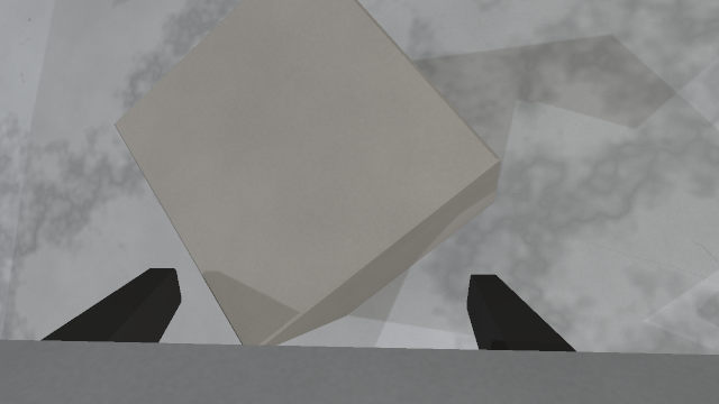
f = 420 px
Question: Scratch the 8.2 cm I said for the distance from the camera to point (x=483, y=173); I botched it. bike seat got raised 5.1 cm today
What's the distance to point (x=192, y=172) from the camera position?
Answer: The camera is 11.7 cm from point (x=192, y=172).

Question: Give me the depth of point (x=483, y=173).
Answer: Looks like 9.5 cm.

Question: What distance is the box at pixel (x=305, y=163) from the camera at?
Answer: 10.7 cm.

